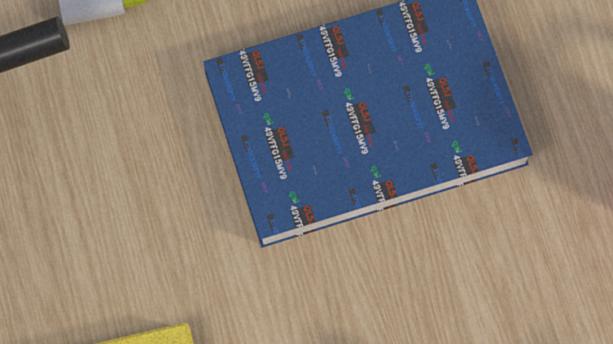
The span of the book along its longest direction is 0.18 m.
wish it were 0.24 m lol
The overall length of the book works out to 0.18 m.
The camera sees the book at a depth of 1.22 m.
